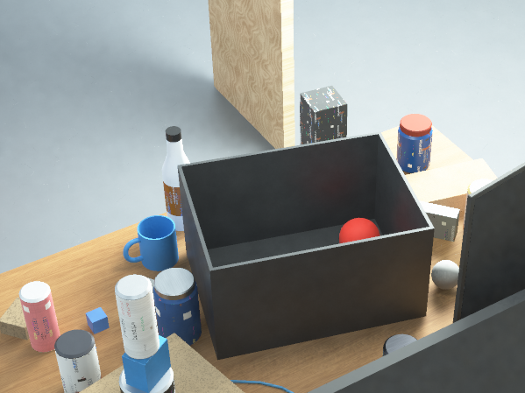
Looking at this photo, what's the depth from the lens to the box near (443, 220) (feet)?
7.2
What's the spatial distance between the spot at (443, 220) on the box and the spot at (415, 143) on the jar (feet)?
0.7
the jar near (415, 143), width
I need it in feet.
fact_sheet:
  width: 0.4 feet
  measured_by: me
0.4
